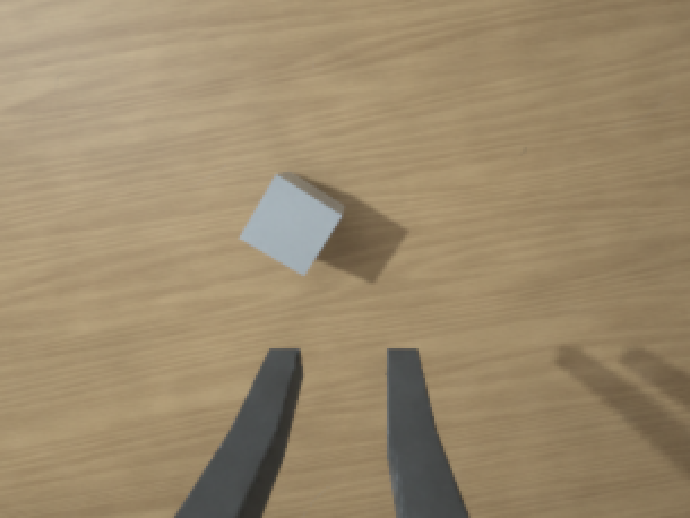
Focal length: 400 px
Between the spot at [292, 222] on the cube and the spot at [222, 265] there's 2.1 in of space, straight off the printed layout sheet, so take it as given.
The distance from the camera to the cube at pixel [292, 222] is 6.1 in.
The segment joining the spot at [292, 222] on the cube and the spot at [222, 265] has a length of 2.1 in.
